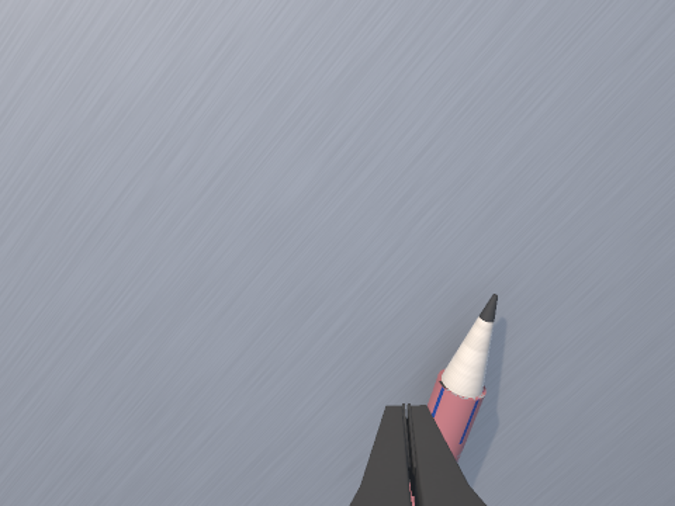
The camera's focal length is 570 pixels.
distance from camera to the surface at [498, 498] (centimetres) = 23.5
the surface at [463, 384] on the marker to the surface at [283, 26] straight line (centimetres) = 12.1
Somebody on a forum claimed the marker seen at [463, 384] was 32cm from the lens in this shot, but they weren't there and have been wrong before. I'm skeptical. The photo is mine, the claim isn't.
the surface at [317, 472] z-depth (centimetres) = 21.2
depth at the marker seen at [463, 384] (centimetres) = 18.5
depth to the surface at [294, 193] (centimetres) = 16.2
